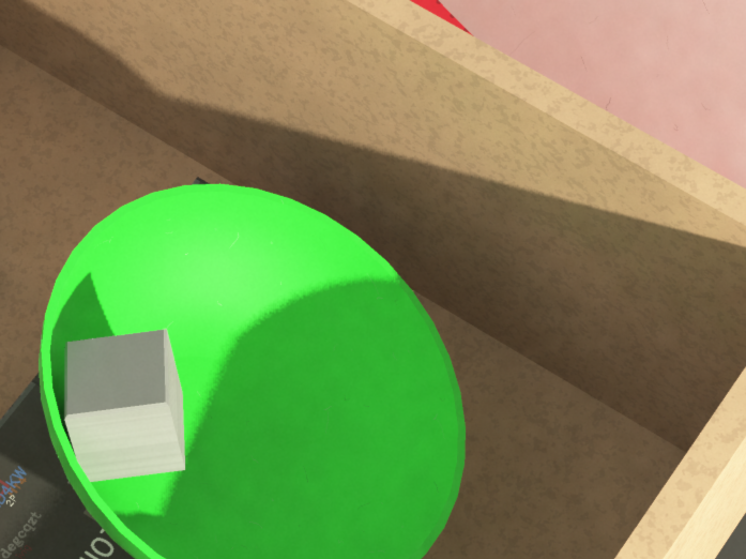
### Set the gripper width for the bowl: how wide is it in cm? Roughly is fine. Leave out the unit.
16

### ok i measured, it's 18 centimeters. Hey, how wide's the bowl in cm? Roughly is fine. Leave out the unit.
18

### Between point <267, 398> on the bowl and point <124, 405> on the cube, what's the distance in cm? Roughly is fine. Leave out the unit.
12

